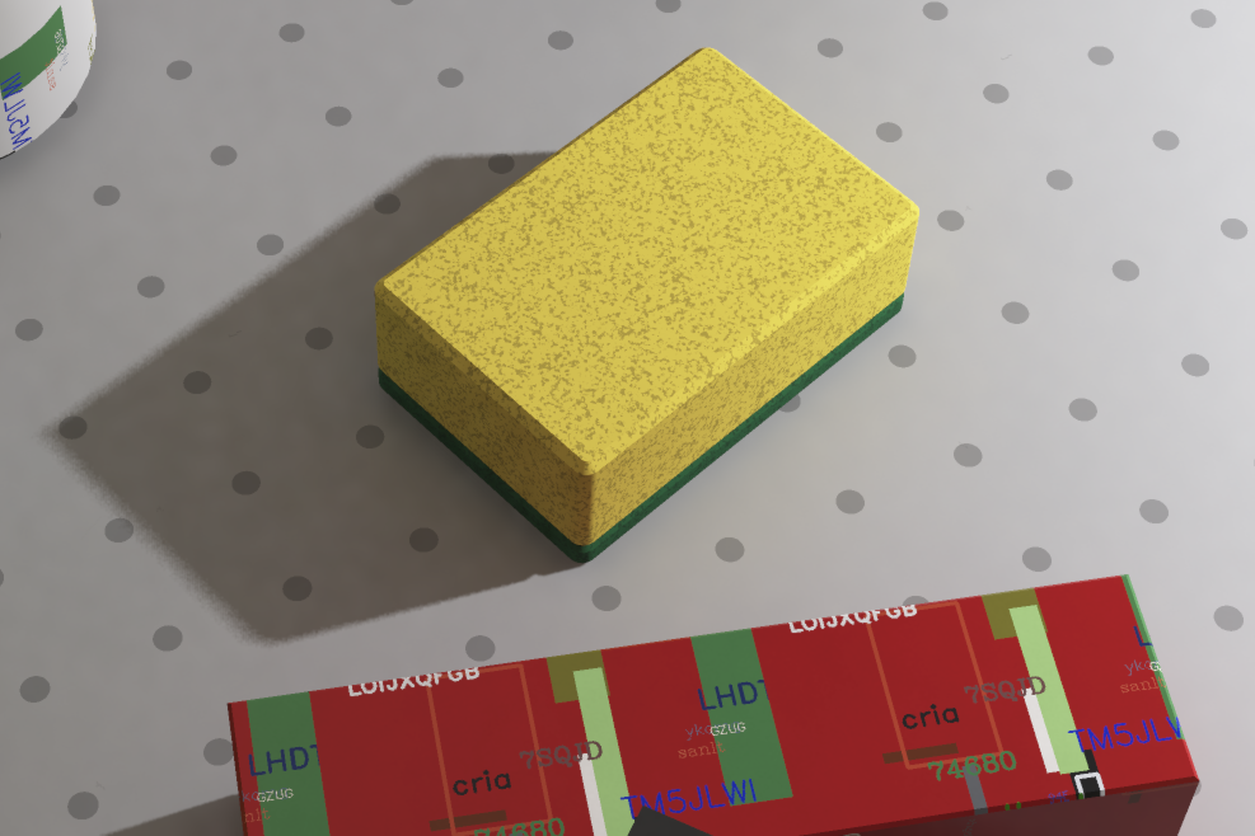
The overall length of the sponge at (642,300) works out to 107 mm.
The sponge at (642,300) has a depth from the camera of 628 mm.
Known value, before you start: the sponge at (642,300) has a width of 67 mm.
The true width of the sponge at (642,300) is 67 mm.
